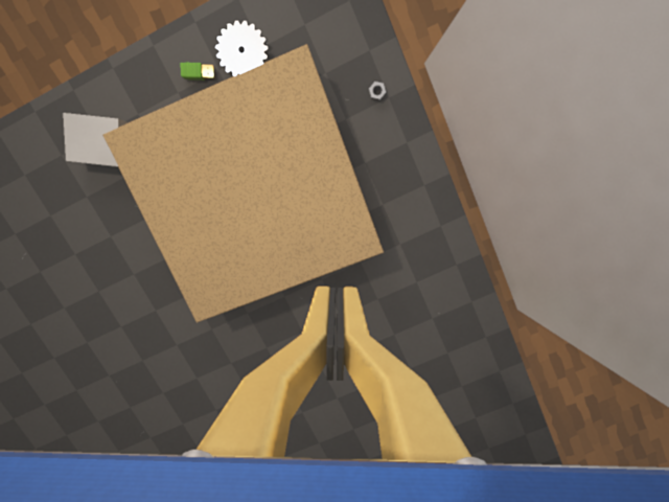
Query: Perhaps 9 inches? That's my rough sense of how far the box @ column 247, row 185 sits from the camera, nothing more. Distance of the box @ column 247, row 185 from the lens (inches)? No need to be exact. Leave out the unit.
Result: 12
